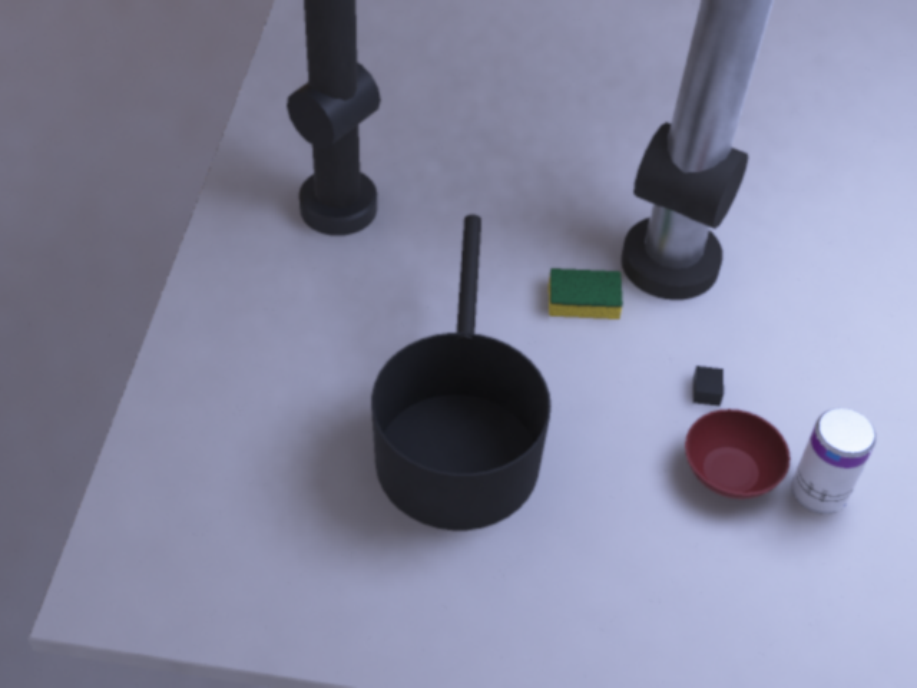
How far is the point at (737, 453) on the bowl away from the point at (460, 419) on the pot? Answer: approximately 0.33 m
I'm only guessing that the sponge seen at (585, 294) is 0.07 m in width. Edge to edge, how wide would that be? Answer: approximately 0.06 m
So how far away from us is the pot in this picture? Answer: approximately 1.57 m
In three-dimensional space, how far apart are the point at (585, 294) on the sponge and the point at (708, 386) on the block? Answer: approximately 0.2 m
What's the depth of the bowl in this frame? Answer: approximately 1.55 m
